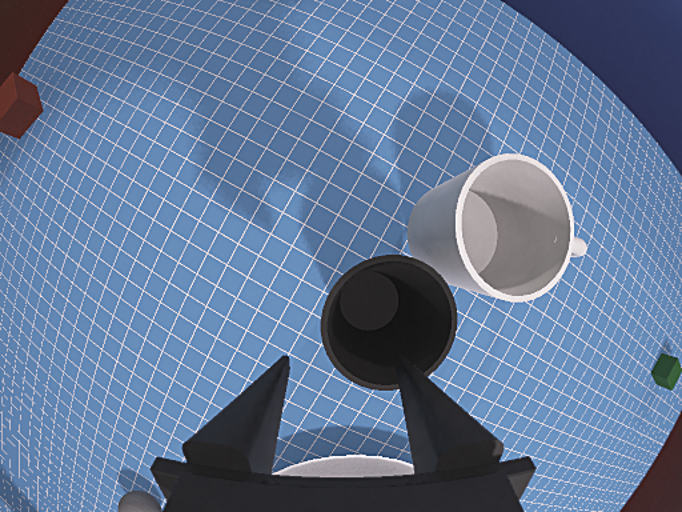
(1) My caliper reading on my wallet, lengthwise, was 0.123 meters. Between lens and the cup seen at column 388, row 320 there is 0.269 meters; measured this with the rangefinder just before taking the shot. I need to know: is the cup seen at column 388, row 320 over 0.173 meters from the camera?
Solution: yep
